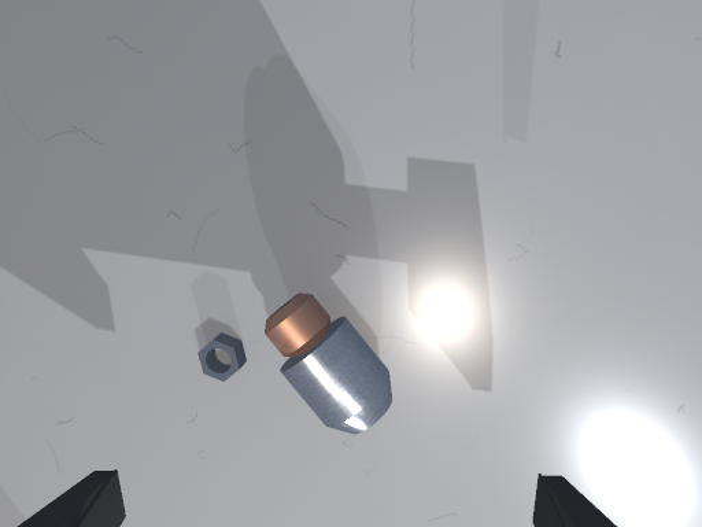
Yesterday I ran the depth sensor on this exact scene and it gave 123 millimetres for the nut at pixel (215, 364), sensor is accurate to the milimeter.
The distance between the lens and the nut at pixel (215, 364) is 123 millimetres.
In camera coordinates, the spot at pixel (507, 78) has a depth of 99 millimetres.
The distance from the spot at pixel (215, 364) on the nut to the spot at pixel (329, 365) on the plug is 37 millimetres.
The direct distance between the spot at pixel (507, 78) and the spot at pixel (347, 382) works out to 68 millimetres.
